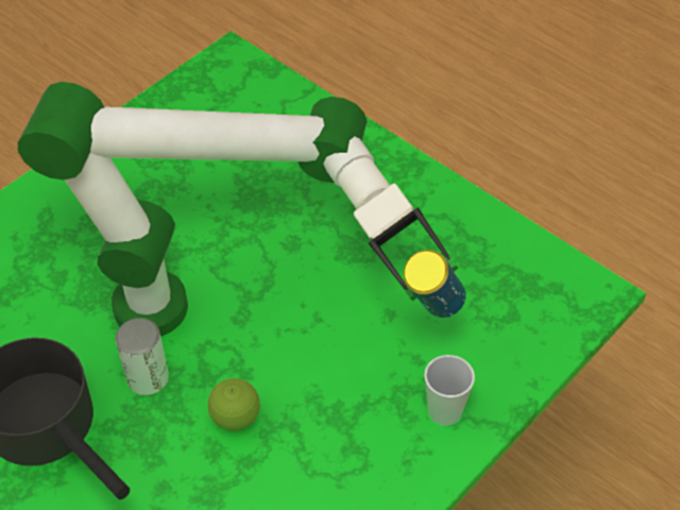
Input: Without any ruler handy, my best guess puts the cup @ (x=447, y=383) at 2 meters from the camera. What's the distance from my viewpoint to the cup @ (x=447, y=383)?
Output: 1.8 meters
